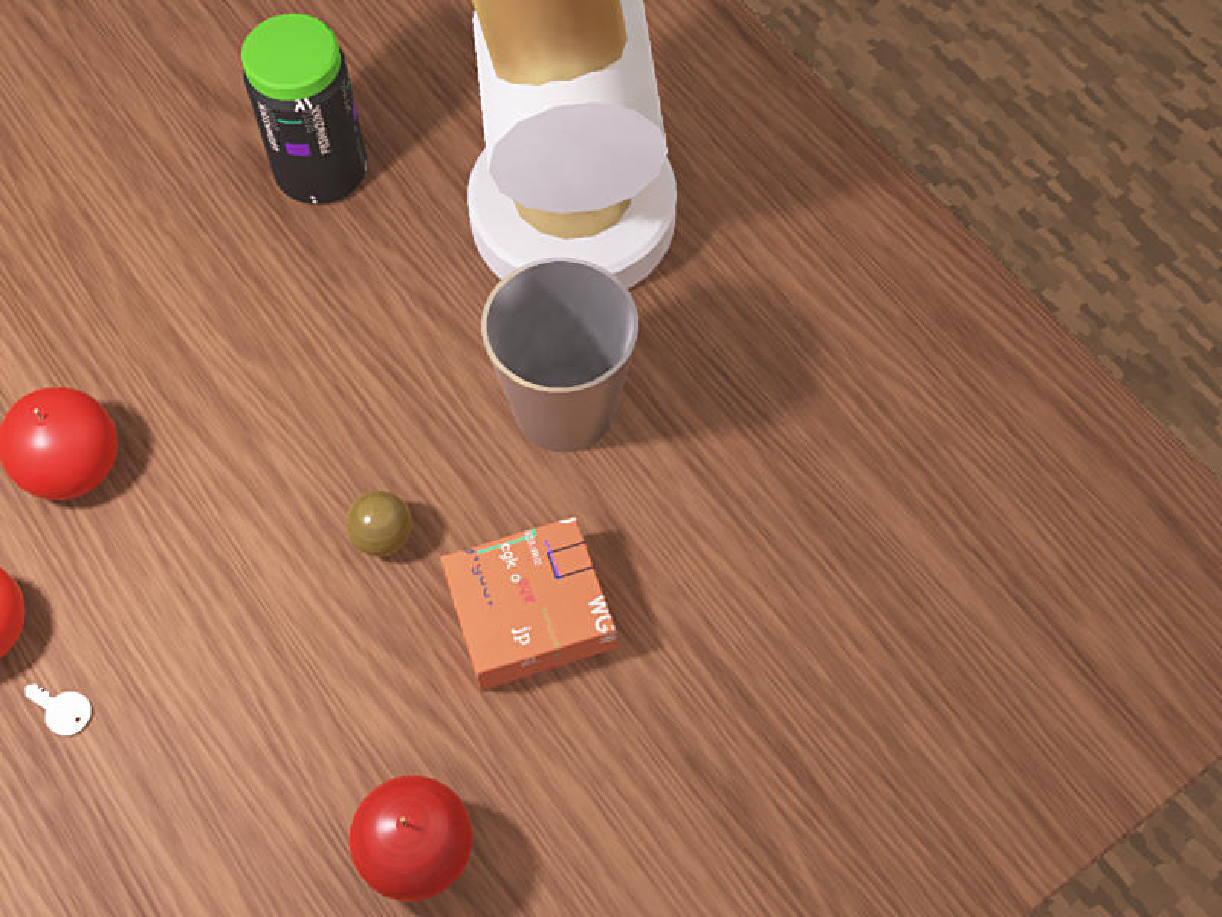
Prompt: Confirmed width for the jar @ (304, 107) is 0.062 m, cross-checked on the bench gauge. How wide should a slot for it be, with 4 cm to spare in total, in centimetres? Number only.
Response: 10.2

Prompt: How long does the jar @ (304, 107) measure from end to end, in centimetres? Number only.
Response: 13.1

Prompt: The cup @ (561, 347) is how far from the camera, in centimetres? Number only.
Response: 102.9

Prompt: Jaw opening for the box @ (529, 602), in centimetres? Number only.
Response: 8.4

